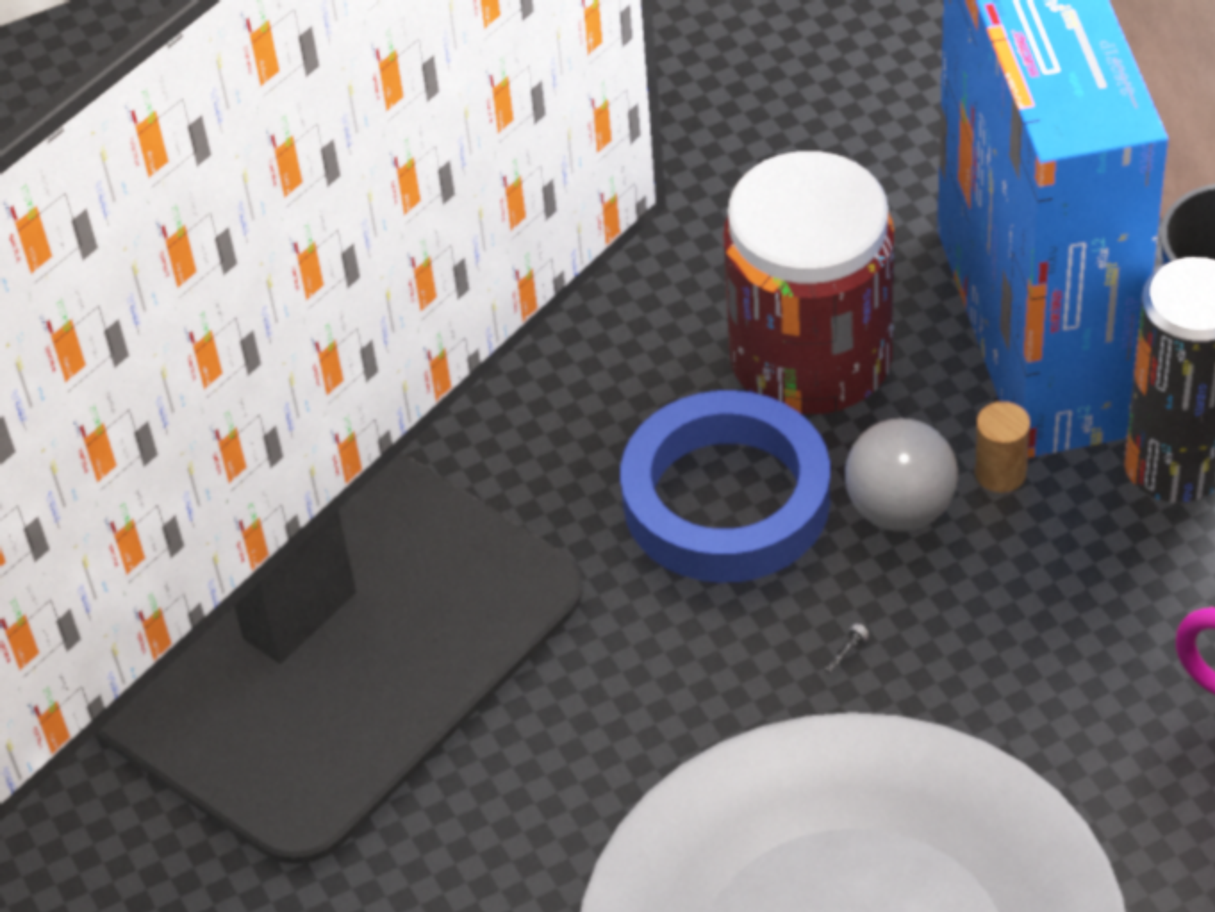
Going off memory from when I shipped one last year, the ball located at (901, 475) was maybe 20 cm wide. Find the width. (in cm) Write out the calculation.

Distance ≈ 156.2 cm
Edges: (846, 475), (955, 475)
Size in pixels = 955 - 846 = 109 px
Focal length ≈ 3120 px
True size = distance × size in pixels / focal length = 156.2 × 109 / 3120 = 5.5 cm
